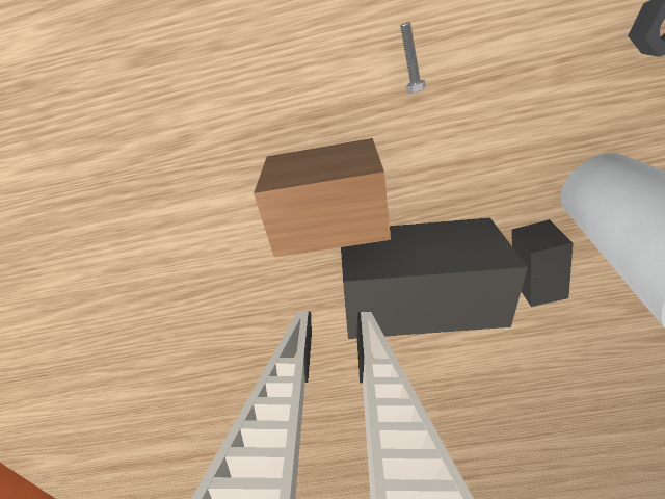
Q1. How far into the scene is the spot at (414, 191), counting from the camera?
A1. 25cm

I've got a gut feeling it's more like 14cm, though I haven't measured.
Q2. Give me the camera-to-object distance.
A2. 25cm

